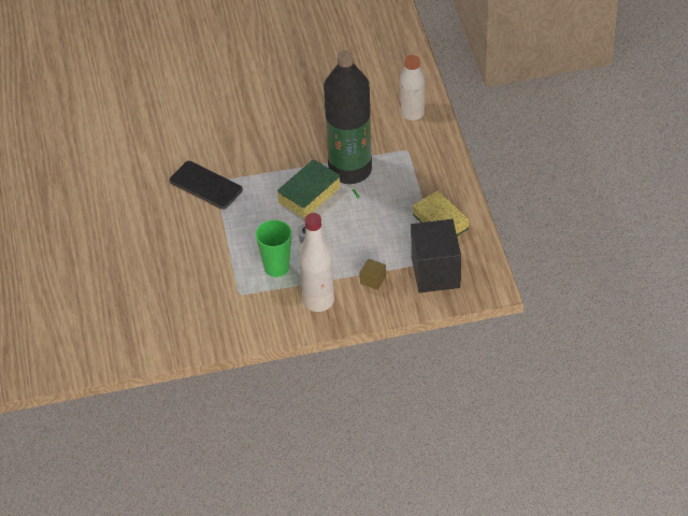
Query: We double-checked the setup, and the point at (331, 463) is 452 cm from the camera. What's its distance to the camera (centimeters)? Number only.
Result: 452
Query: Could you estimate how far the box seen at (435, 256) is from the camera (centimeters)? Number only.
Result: 363
